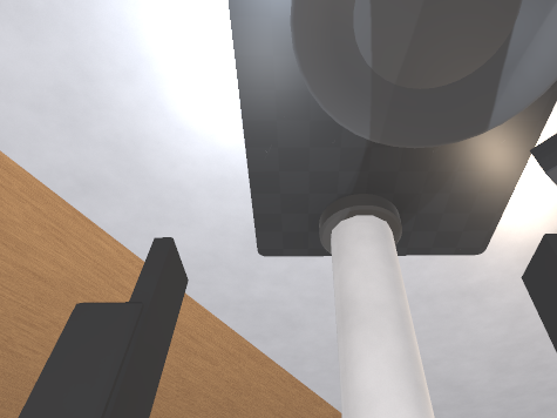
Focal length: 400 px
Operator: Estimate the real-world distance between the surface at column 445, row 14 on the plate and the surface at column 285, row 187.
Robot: About 213 mm
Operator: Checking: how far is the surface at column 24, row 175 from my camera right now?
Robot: About 1334 mm
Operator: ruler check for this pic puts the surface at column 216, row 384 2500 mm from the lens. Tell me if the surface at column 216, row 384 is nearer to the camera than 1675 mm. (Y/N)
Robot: N
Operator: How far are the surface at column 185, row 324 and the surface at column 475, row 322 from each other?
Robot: About 1632 mm
